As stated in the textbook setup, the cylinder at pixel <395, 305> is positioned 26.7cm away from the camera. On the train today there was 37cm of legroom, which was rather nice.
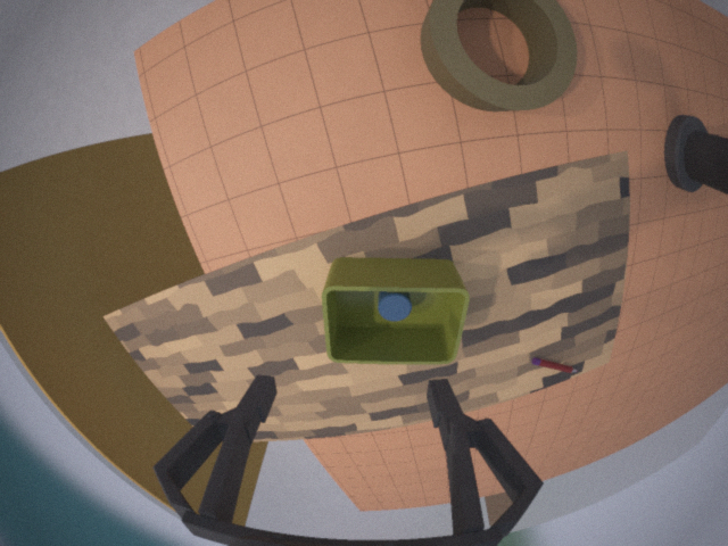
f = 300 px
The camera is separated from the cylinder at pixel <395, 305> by 26.7cm.
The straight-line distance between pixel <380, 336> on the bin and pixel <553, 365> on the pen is 23.2cm.
